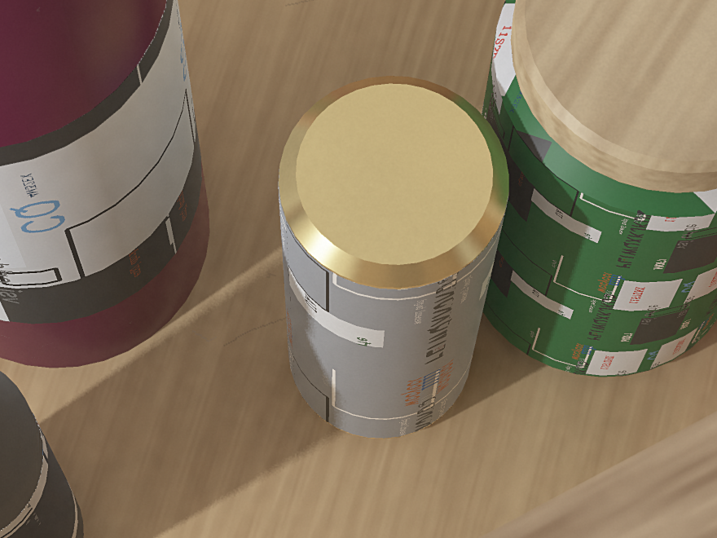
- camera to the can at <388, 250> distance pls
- approximately 43 centimeters
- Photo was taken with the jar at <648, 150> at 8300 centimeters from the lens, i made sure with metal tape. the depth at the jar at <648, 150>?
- It looks closer to 43 centimeters, so I'd double-check that 8300 centimeters.
